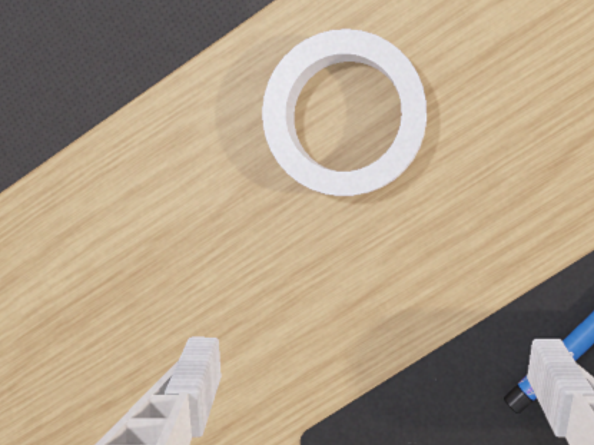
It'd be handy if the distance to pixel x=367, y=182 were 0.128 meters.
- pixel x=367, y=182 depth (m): 0.37
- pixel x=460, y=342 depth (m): 0.385
